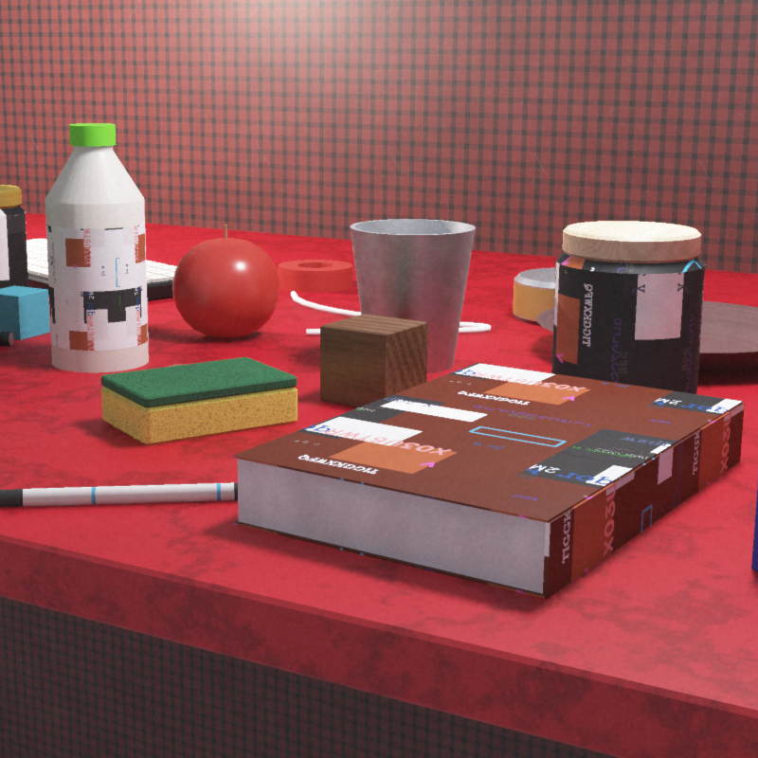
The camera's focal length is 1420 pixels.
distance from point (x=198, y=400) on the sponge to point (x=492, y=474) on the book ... 8.7 in
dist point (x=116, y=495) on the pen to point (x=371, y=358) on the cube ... 8.7 in
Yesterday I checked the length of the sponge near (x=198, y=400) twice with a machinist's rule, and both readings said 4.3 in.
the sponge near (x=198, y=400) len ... 4.3 in
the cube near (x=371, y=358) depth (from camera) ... 32.8 in
